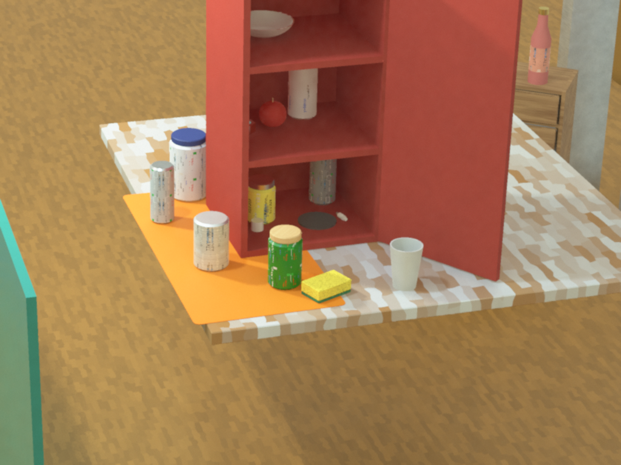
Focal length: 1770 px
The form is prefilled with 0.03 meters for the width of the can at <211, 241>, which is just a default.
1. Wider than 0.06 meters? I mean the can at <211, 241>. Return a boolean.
True
